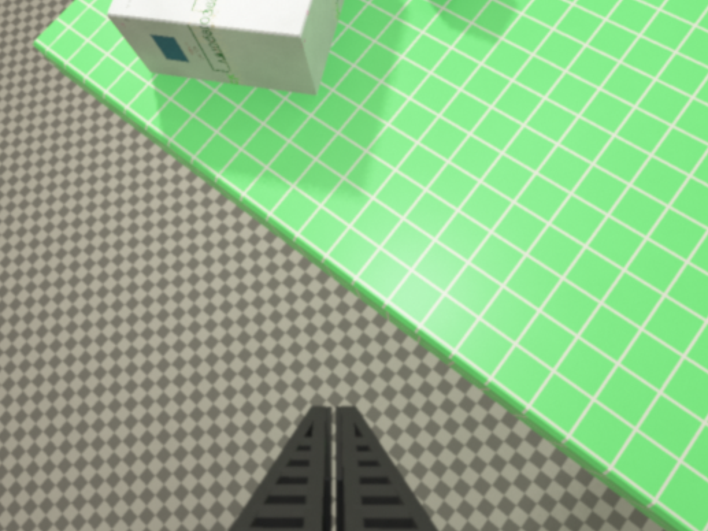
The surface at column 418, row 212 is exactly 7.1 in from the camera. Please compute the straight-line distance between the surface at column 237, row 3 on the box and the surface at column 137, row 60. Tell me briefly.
Straight line: 2.7 in.
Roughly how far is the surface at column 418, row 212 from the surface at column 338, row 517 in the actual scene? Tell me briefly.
Straight line: 4.8 in.
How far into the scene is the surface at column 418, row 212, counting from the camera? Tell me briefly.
Using the given value, 7.1 in.
